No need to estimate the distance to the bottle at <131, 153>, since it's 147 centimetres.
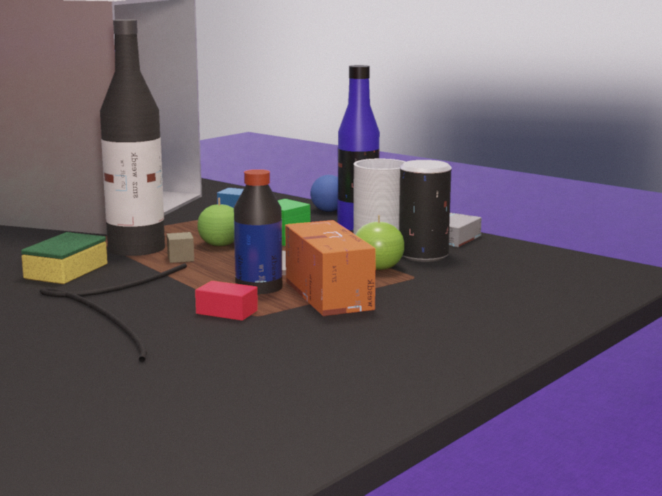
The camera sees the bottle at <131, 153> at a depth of 147 centimetres.
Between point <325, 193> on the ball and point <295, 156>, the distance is 573 centimetres.
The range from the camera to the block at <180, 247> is 147 centimetres.
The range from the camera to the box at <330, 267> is 124 centimetres.
